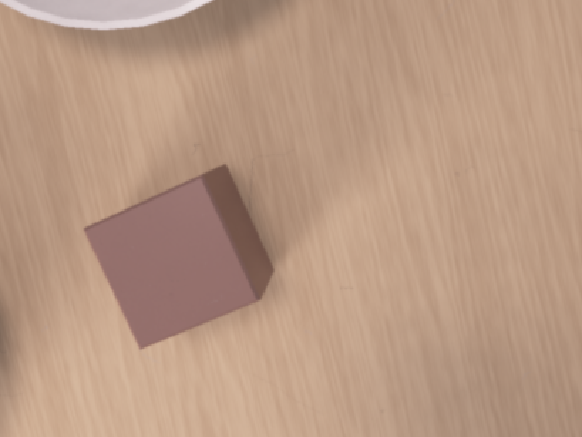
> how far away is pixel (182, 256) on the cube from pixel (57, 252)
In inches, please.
Close to 3.6 inches.
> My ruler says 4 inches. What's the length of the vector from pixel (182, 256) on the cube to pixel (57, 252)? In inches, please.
It comes to 4 inches.
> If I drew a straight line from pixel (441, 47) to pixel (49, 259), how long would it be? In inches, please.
8.9 inches
